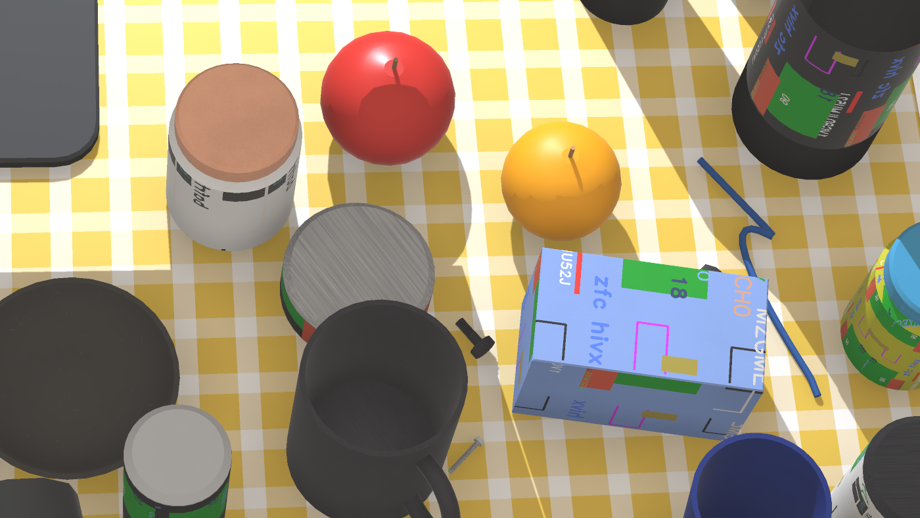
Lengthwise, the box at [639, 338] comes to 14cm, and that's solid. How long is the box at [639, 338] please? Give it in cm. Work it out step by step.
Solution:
Real size = 14.0 cm, as given
No estimate is needed, so the answer is 14.0 cm.
